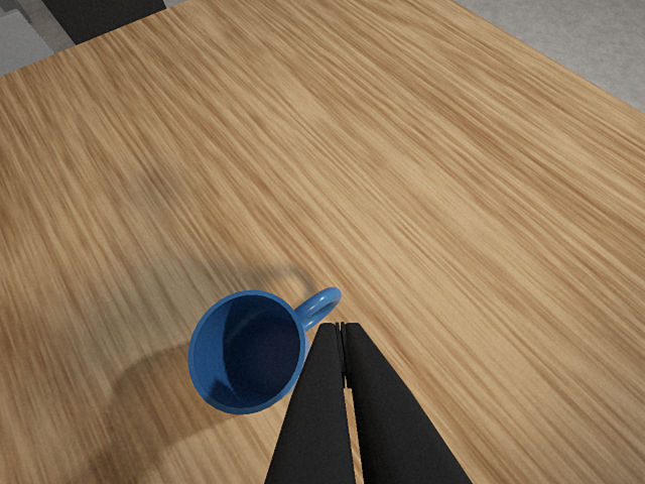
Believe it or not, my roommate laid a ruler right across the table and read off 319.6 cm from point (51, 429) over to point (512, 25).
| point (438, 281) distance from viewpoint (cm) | 32.3 |
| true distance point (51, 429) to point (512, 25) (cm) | 319.6 |
